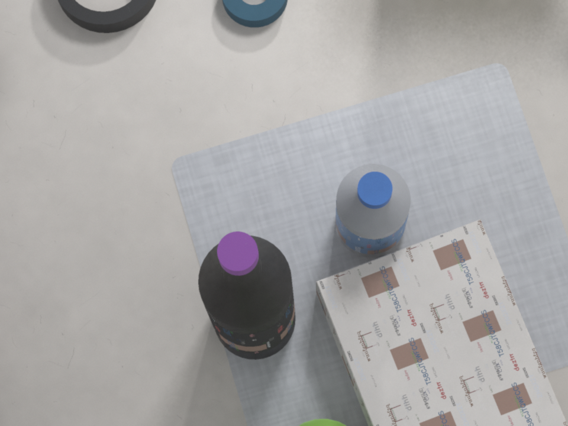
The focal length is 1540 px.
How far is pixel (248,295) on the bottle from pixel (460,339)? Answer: about 0.25 m
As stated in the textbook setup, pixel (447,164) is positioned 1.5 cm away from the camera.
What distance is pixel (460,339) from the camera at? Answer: about 1.36 m
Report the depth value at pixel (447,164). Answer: It looks closer to 1.46 m, so I'd double-check that 1.5 cm.
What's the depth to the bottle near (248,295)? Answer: about 1.2 m
